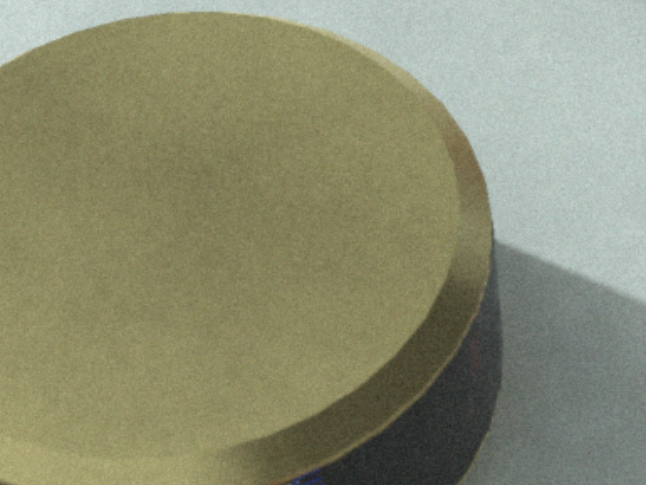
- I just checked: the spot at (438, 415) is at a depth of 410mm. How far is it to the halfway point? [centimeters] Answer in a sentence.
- That would be 20.5 cm.
